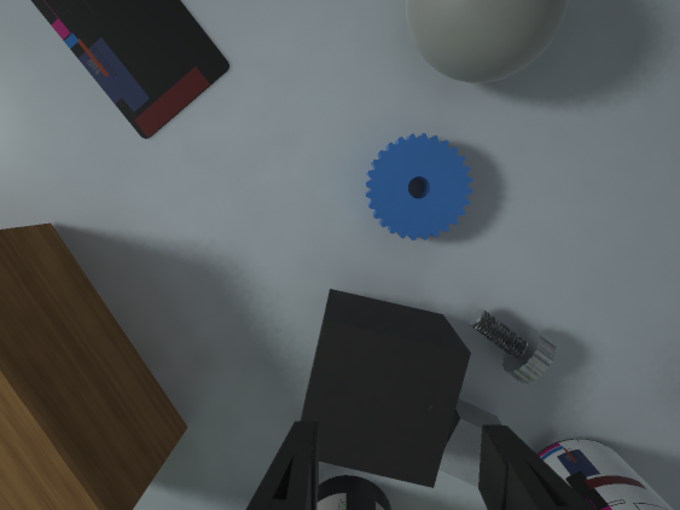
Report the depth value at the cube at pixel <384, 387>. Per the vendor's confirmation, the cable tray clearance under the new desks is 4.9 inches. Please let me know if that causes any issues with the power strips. Around 7.4 inches.
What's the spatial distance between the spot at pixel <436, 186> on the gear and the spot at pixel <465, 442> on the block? Around 4.5 inches.
